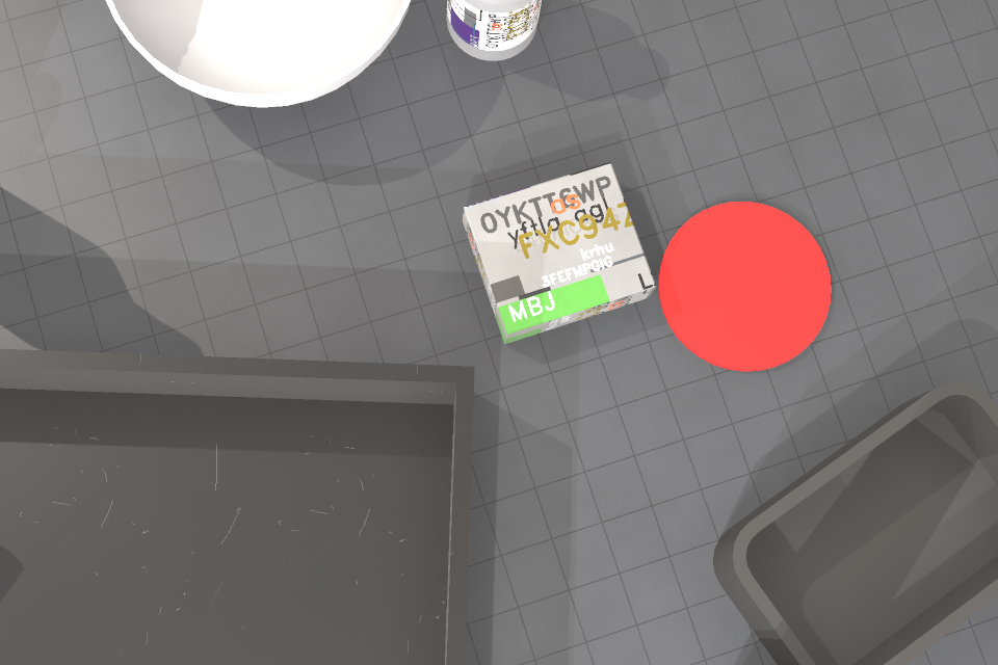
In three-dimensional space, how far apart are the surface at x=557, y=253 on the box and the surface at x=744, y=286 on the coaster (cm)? 11 cm
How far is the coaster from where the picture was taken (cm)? 81.7 cm
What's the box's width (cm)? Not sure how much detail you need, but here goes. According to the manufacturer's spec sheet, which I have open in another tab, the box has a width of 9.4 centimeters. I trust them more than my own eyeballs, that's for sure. 9.4 cm
